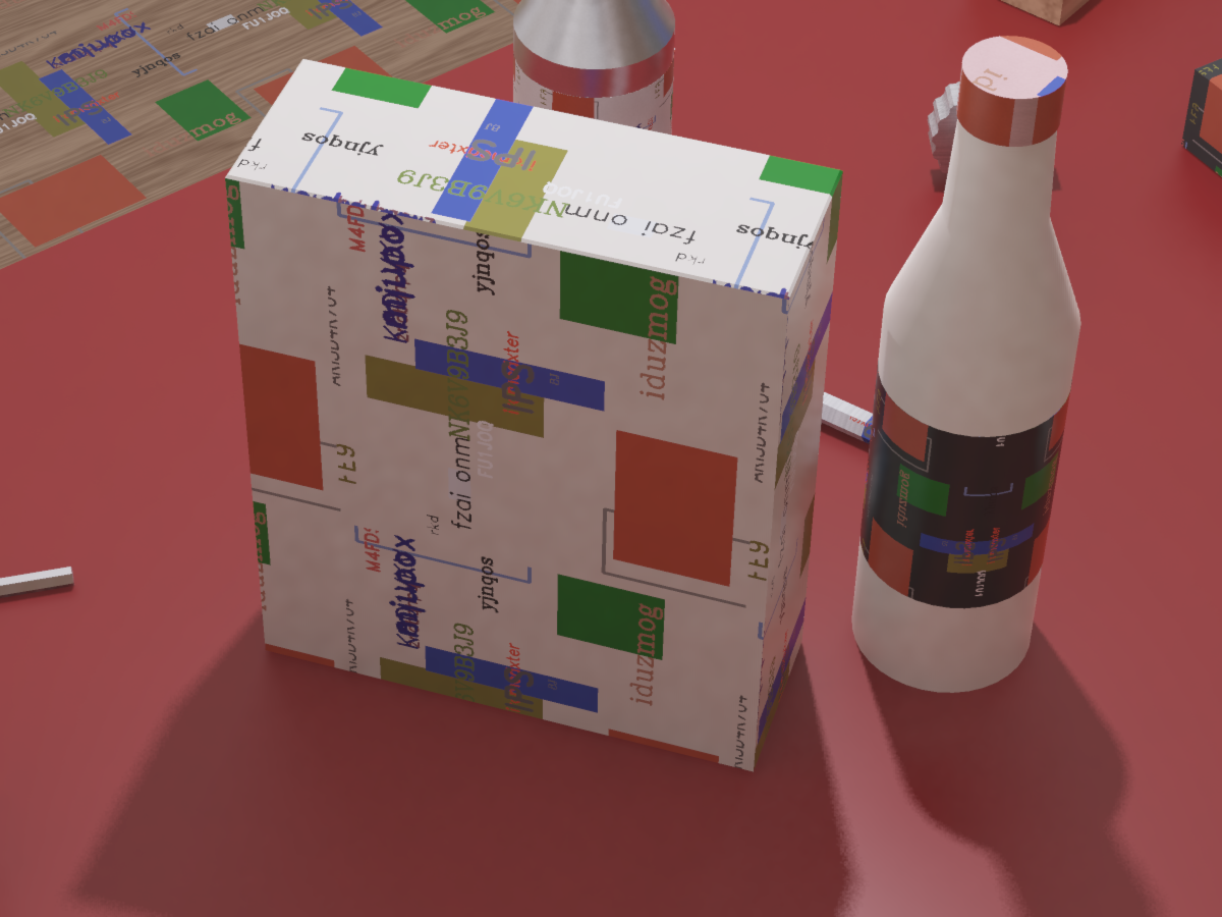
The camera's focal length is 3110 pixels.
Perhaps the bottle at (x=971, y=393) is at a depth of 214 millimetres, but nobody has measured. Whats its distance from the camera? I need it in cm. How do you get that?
Actual size: about 5.8 cm
Edge pixels: (879, 350), (1071, 377)
Size in pixels = sqrt((1071 - 879)^2 + (377 - 350)^2) = 194 px
Depth = focal length * actual size / size in pixels = 3110 * 5.8 / 194 = 93.0 cm
